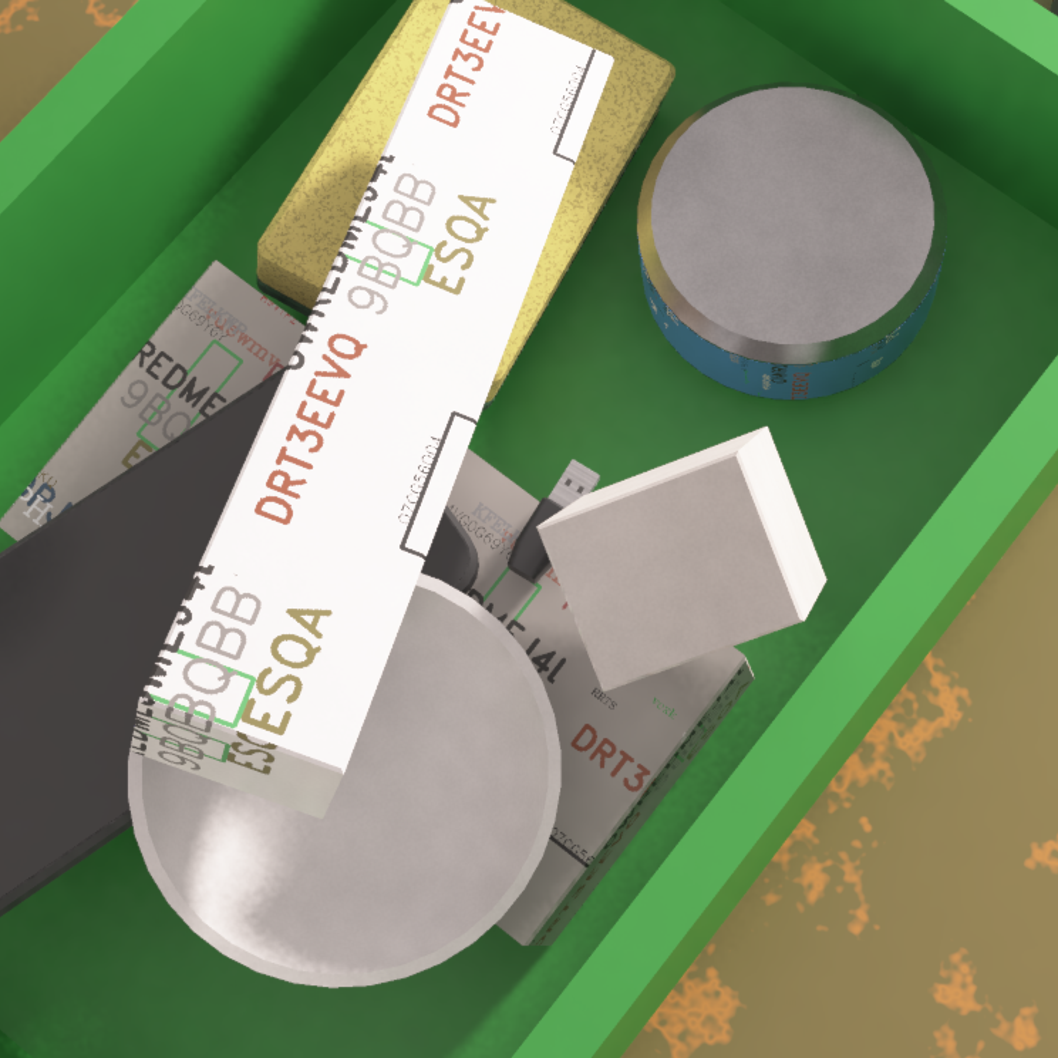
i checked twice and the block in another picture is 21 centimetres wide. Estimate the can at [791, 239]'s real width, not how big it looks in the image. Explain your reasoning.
Distance ≈ 52.7 cm
Endpoints: (639, 241), (944, 241)
Size in the image = 944 - 639 = 305 px
Focal length ≈ 1950 px
Actual size = distance * size in the image / focal length = 52.7 * 305 / 1950 = 8.2 cm
